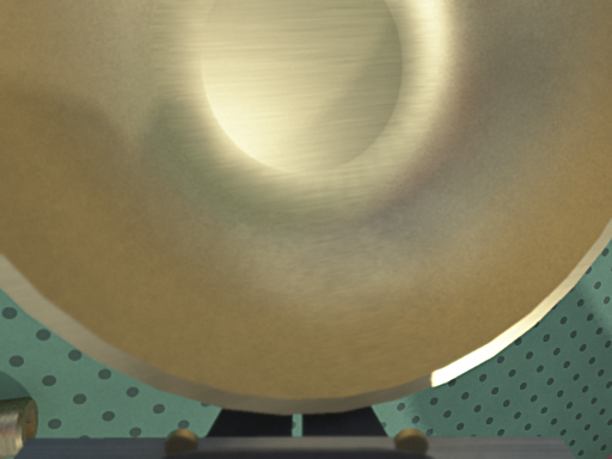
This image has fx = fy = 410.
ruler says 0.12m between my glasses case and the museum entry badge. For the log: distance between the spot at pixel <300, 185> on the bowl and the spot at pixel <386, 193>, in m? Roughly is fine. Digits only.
0.02
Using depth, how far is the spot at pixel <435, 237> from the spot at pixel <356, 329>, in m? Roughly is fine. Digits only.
0.03
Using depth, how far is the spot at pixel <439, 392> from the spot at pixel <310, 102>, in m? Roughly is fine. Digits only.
0.1
